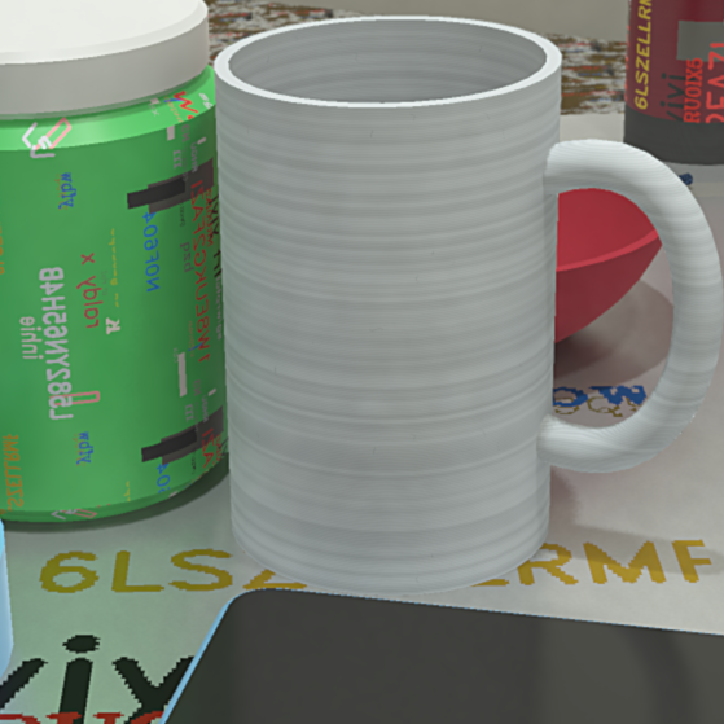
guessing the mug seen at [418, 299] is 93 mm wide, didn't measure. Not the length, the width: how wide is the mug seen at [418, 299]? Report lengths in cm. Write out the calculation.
Depth ≈ 44.7 cm
Opposite edges: (224, 312), (721, 293)
Size in the image = √((721 - 224)² + (312 - 293)²) = 497 px
Focal length ≈ 2140 px
Actual size = depth × size in the image / focal length = 44.7 × 497 / 2140 = 10.4 cm
